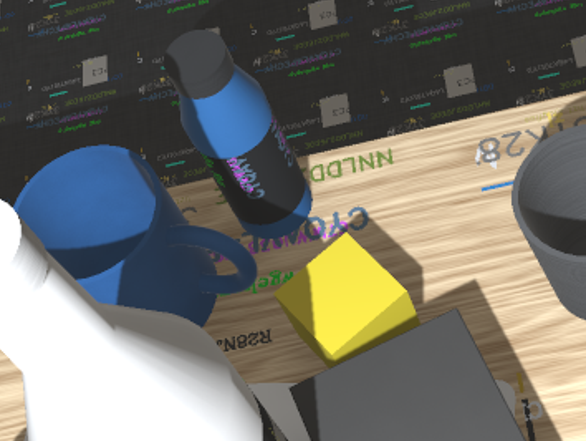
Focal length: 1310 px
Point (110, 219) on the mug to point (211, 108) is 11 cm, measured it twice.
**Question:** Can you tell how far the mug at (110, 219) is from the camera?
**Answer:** 65 cm

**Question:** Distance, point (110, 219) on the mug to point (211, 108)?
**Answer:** 11 cm

